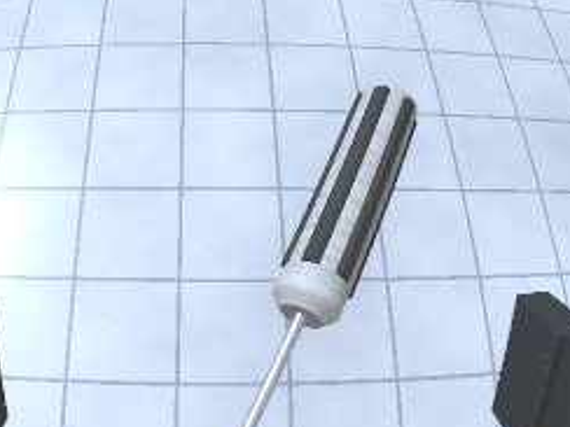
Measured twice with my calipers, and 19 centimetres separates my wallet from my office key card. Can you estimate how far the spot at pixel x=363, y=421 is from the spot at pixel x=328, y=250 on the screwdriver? 4.2 centimetres
